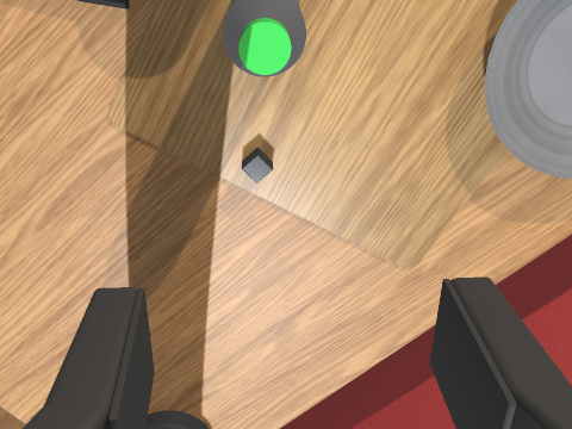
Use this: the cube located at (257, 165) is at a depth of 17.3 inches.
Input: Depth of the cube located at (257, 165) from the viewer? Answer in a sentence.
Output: Seen from the camera, the cube located at (257, 165) lies at a depth of 17.3 inches.
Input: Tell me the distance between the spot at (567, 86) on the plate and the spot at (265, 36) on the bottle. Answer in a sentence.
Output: The vector from the spot at (567, 86) on the plate to the spot at (265, 36) on the bottle has a length of 9.5 inches.
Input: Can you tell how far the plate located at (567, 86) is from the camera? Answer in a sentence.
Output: The plate located at (567, 86) sits 17.1 inches from the camera.
